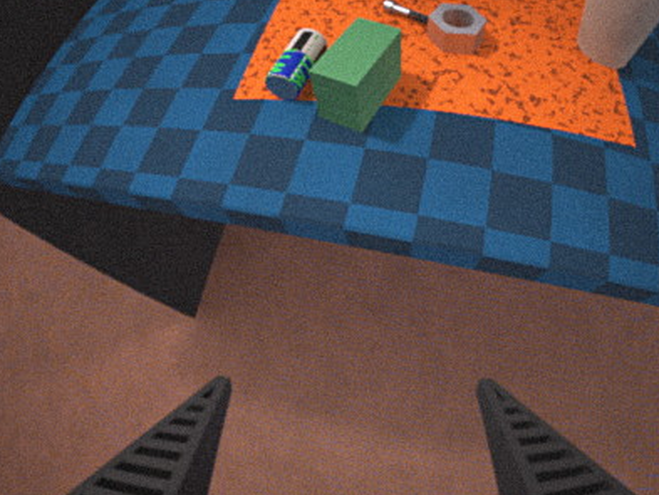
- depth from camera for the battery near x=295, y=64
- Roughly 10 in.
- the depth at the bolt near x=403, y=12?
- Roughly 11.3 in.
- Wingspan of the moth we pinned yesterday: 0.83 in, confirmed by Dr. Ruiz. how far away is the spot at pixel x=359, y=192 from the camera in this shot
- Roughly 9.4 in.
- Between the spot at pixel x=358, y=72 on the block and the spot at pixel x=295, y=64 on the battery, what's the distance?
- Roughly 2.3 in.
